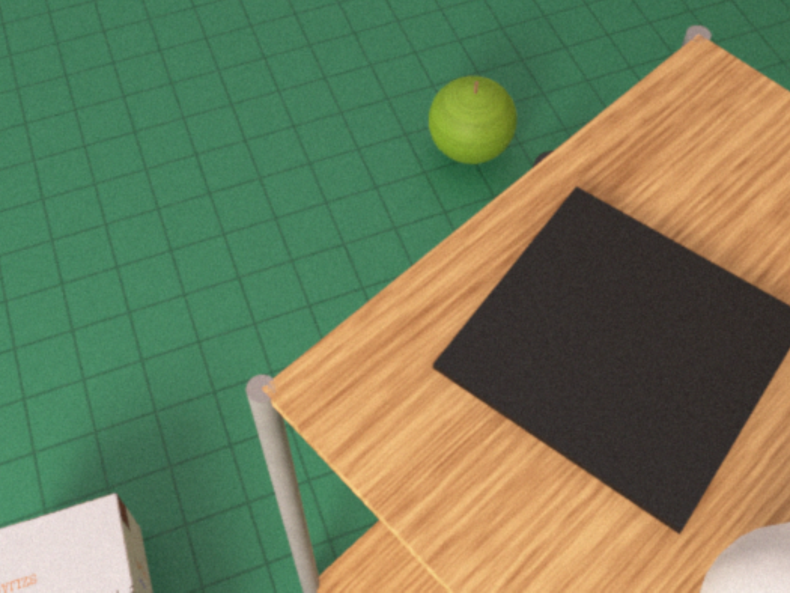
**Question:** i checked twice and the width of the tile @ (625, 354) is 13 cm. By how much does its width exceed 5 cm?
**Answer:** 8 cm.

